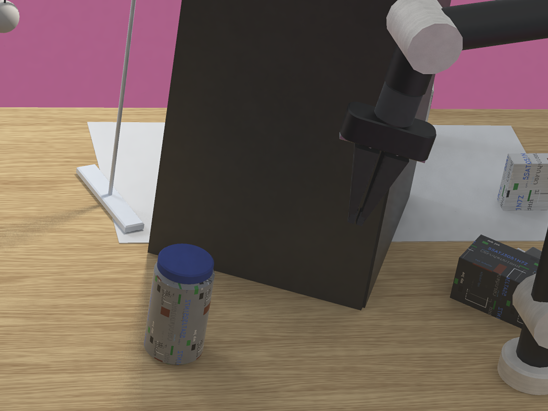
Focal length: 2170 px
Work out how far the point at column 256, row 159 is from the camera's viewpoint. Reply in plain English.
Depth: 9.4 feet.
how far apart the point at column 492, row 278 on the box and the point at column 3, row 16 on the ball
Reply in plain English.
Somewhere around 2.5 feet.
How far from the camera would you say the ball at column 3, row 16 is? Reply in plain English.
The camera is 9.2 feet from the ball at column 3, row 16.
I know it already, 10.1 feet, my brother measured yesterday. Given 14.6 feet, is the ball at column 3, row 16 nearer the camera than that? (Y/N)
Y
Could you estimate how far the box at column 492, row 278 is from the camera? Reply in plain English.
That's 10.7 feet.
